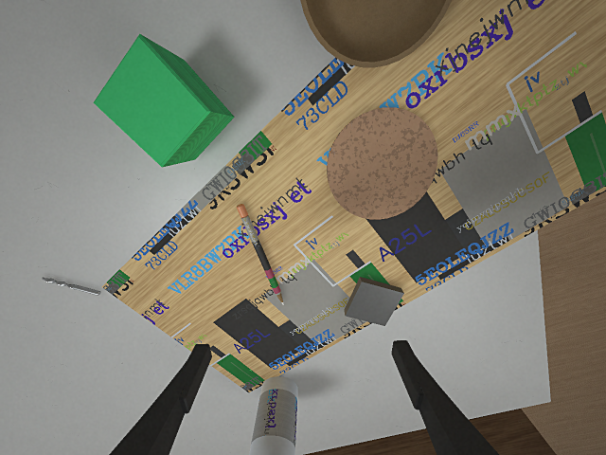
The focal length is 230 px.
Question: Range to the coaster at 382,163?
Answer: About 7.1 inches

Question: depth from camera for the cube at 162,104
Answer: About 5.1 inches

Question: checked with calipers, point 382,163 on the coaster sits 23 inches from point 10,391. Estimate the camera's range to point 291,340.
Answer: About 10.8 inches

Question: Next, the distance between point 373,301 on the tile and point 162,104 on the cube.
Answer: About 9.5 inches

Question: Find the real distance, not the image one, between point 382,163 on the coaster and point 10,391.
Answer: 23 inches

